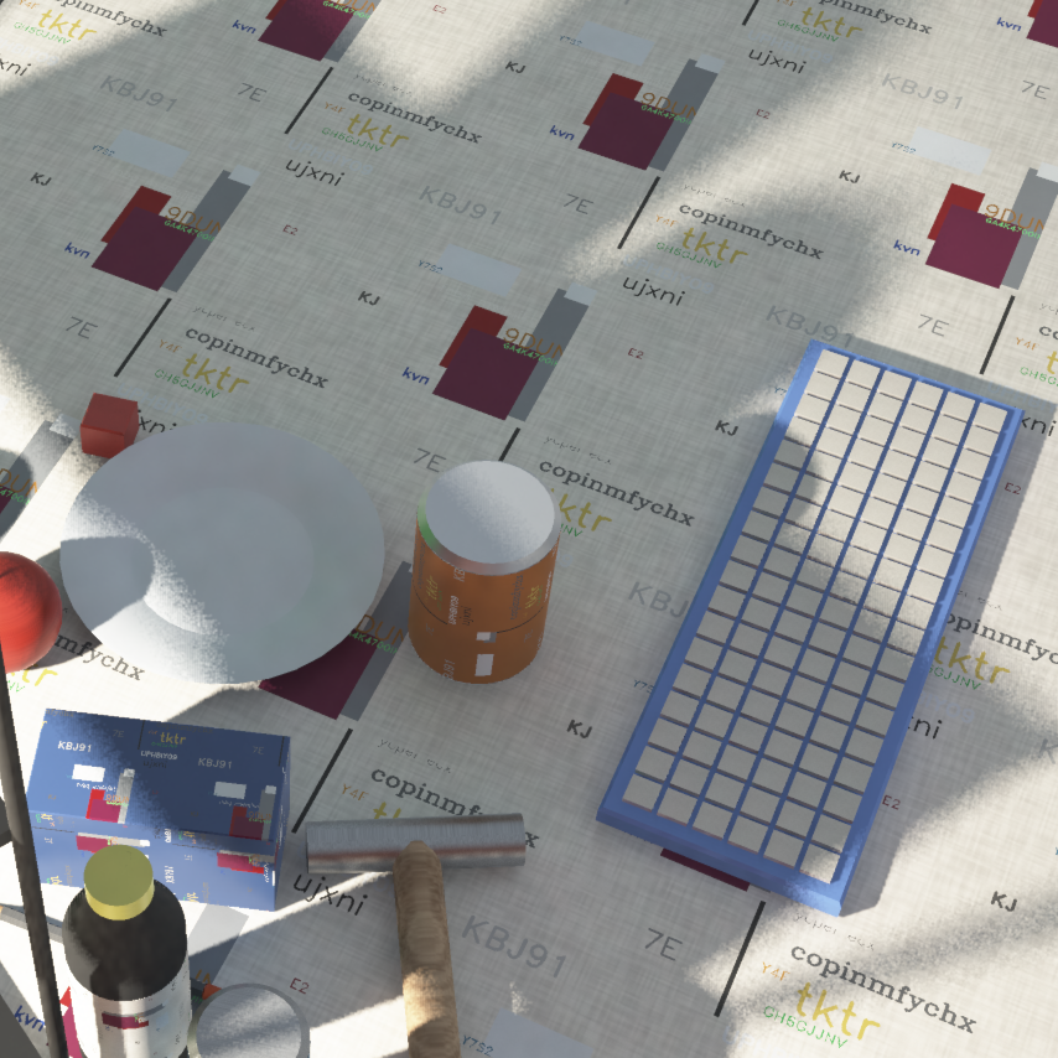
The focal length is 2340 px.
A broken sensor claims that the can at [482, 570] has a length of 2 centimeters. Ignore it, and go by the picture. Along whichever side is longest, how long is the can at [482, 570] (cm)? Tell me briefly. That's around 12.5 cm.
